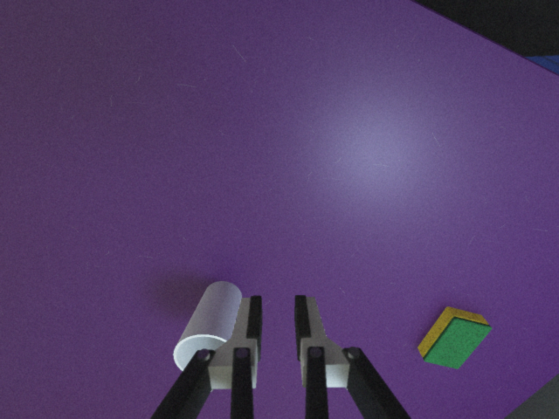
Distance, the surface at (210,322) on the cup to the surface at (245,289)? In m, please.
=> 0.092 m.
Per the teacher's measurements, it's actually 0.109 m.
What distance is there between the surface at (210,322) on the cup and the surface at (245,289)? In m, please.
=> 0.109 m.
